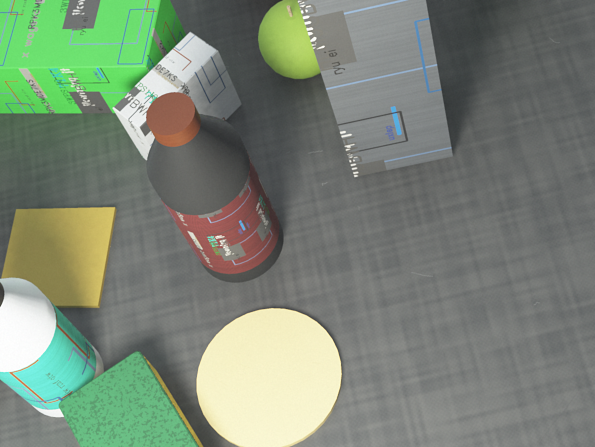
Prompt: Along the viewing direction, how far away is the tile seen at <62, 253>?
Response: 873 mm

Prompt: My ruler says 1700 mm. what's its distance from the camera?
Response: 1700 mm

